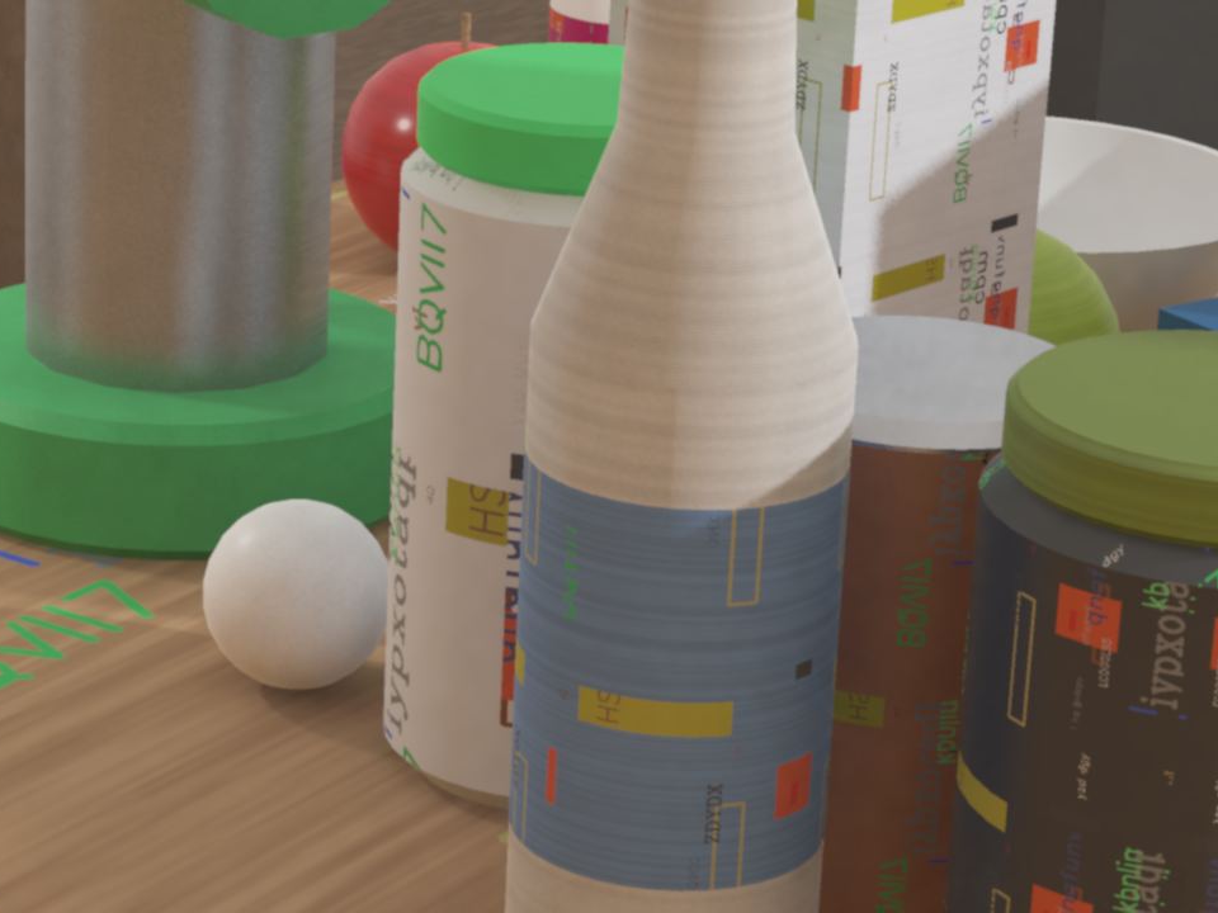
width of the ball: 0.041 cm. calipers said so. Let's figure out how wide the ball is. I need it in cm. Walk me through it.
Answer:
0.041 cm can't be right, so I'll go by the picture.
Distance: about 97.0 cm
Opposite edges: (204, 594), (387, 594)
Span in pixels = 387 - 204 = 183 px
Focal length: about 4350 px
Actual span = distance * span in pixels / focal length = 97.0 * 183 / 4350 = 4.1 cm
